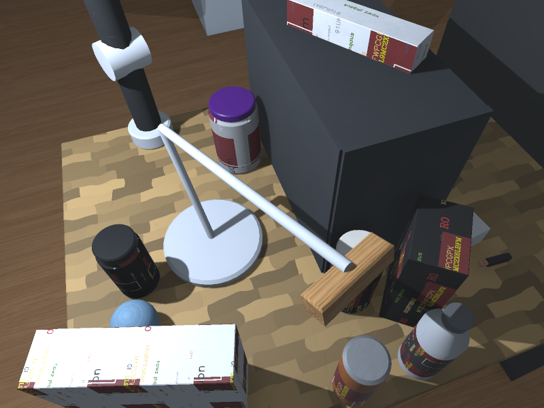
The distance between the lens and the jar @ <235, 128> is 67 cm.
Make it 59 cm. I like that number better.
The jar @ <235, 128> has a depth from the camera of 67 cm.
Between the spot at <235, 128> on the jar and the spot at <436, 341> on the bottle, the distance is 43.7 cm.
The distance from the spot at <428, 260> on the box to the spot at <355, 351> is 12.9 cm.
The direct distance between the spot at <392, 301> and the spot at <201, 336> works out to 26.8 cm.
